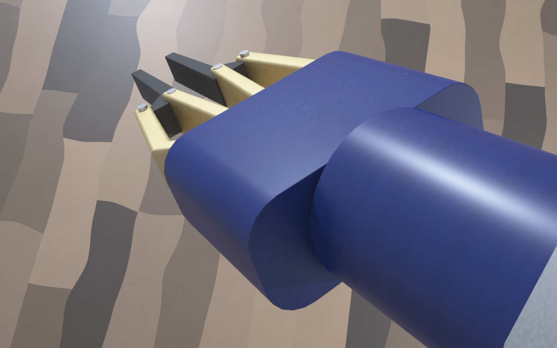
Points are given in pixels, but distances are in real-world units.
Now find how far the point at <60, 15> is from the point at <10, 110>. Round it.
14 cm
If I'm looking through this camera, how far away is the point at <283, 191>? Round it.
15 cm
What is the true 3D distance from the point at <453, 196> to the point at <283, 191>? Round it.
5 cm
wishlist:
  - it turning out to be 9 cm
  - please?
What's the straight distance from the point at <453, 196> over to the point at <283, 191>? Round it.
5 cm
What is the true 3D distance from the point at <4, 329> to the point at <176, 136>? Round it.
29 cm
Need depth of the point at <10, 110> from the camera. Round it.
71 cm
